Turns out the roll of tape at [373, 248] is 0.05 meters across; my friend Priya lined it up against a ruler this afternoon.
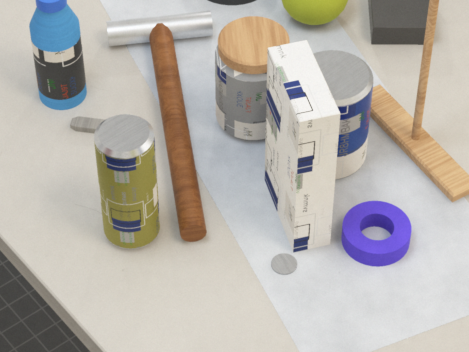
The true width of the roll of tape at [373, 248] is 0.05 meters.
